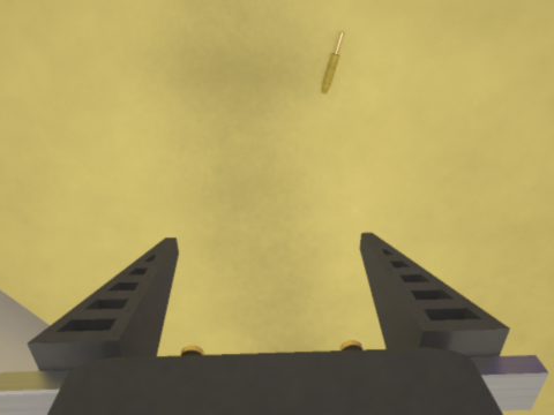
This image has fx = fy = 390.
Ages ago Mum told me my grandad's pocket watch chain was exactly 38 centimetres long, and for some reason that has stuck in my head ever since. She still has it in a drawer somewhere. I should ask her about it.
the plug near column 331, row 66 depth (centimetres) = 33
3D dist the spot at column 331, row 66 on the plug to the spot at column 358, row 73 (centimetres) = 3
